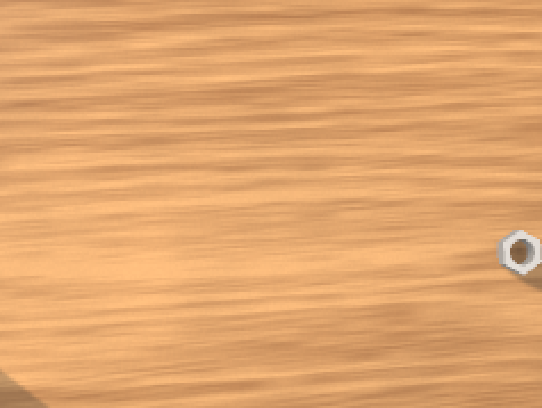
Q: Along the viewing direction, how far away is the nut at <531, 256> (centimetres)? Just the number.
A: 17.2
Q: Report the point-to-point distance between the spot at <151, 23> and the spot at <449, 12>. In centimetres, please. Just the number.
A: 7.7
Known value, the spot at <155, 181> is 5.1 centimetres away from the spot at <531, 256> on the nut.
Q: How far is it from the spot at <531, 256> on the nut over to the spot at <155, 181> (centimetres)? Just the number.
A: 5.1
